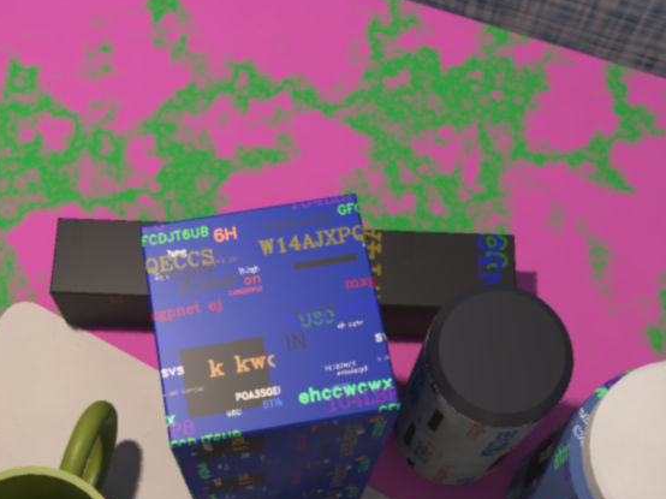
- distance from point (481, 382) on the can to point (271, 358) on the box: 9.8 cm
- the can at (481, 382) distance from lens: 42 cm
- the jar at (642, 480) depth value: 39.7 cm
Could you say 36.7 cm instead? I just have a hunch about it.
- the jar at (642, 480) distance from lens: 39.7 cm
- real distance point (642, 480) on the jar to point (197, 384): 15.5 cm
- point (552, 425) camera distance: 55.3 cm
